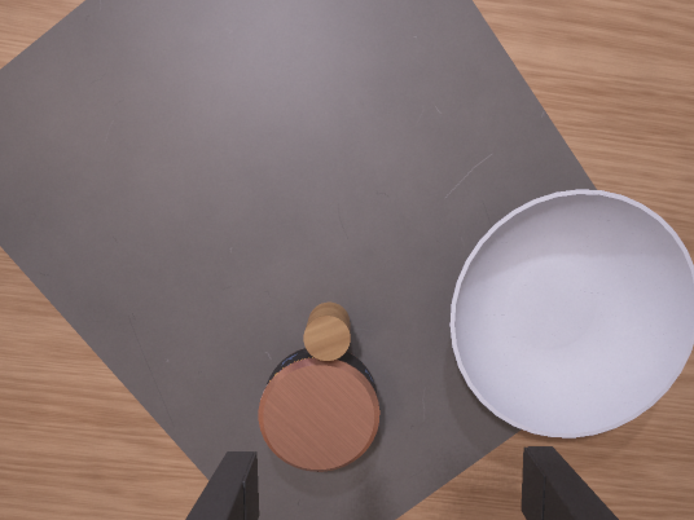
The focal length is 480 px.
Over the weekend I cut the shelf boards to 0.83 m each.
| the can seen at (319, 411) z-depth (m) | 0.33 |
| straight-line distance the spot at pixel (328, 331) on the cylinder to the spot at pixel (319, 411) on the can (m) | 0.06 |
